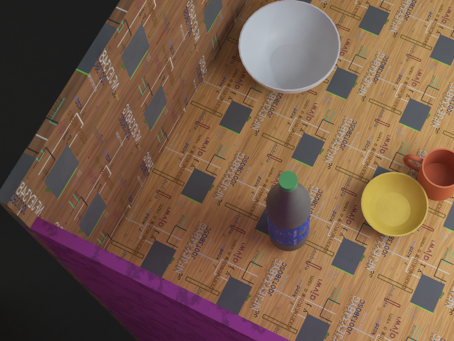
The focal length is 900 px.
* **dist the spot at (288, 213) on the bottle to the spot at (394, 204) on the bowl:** 1 ft
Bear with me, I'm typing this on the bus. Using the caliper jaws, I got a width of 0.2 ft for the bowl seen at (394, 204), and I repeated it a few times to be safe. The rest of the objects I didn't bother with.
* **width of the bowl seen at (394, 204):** 0.2 ft
